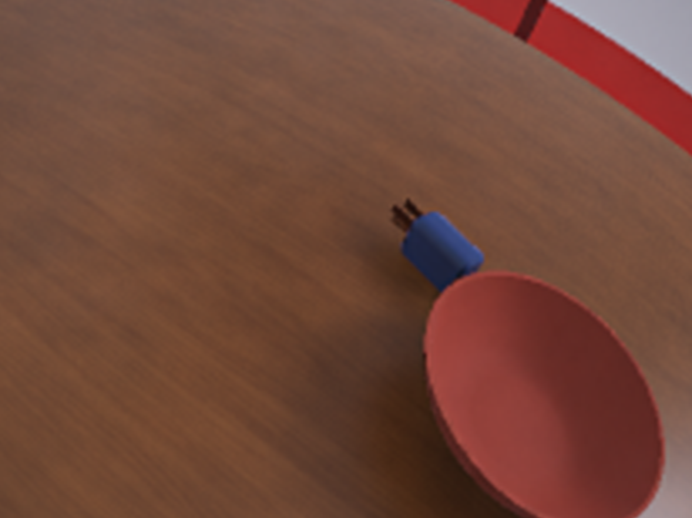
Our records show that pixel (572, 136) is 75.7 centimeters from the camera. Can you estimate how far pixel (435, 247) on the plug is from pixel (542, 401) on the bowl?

12.9 centimeters

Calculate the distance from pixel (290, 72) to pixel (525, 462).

42.6 centimeters

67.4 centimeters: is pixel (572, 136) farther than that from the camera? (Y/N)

Y

